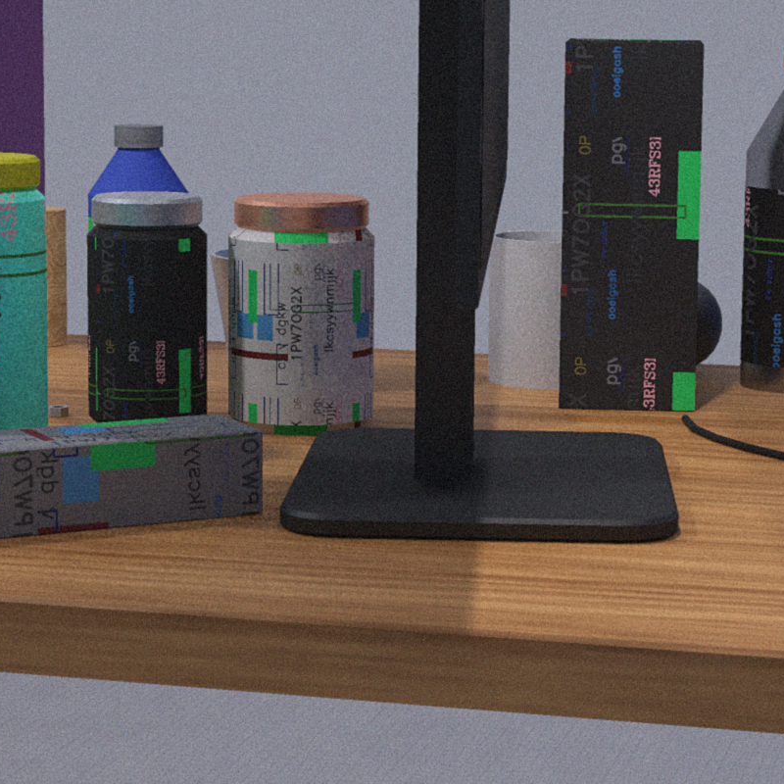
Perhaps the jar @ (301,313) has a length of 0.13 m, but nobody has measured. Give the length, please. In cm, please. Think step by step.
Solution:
Distance from the camera ≈ 134.2 cm
Edge pixels: (301, 192), (301, 434)
Span in pixels = 434 - 192 = 242 px
Focal length ≈ 2630 px
Physical span = distance from the camera · span in pixels / focal length = 134.2 · 242 / 2630 = 12.3 cm
